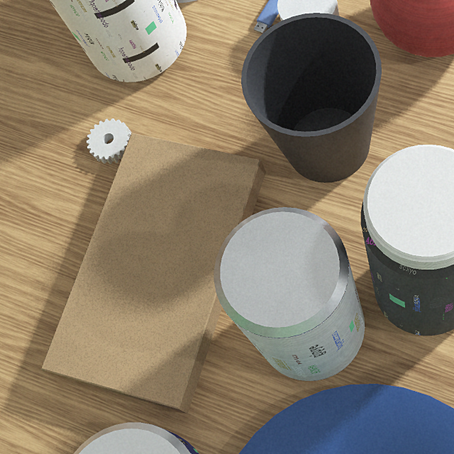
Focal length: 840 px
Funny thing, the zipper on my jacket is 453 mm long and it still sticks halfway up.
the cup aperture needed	77 mm
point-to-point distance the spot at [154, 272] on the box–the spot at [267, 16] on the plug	202 mm
